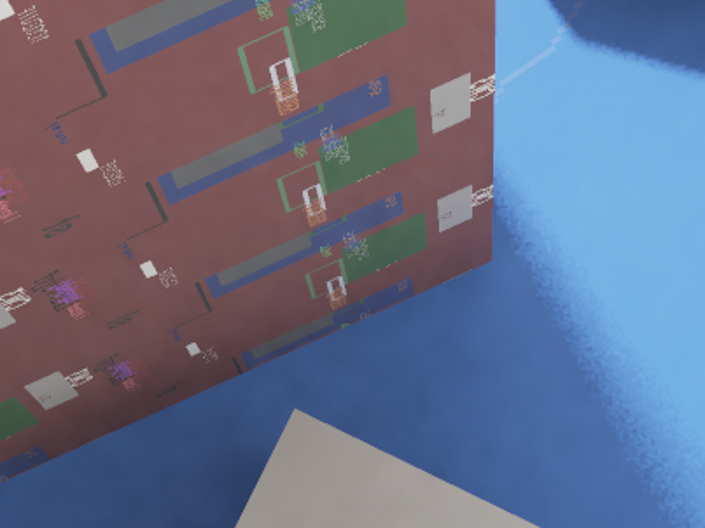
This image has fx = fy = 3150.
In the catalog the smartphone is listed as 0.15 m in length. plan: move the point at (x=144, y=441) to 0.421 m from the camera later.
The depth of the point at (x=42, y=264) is 0.315 m.
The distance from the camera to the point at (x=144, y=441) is 0.42 m.
